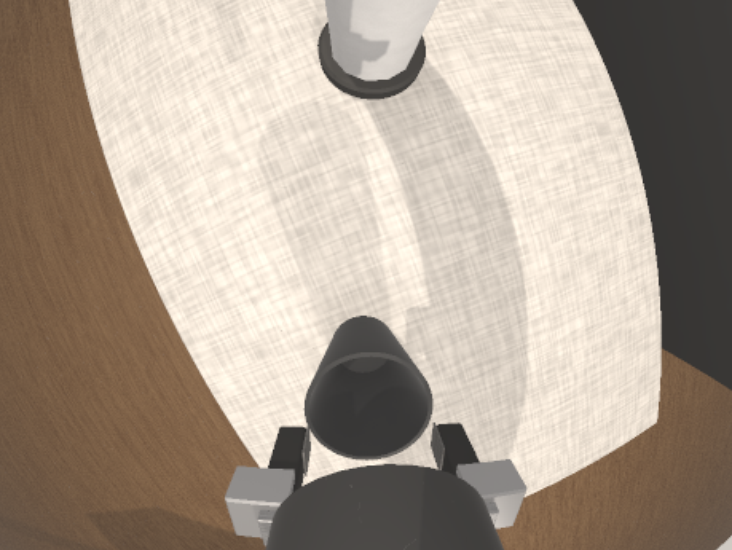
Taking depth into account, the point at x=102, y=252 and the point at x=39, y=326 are 0.5 meters apart.
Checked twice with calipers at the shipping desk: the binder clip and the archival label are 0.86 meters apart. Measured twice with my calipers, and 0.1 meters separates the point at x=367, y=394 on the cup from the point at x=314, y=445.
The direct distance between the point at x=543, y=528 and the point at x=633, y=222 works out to 1.53 meters.
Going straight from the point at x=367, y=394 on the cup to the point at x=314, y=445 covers 0.1 meters.
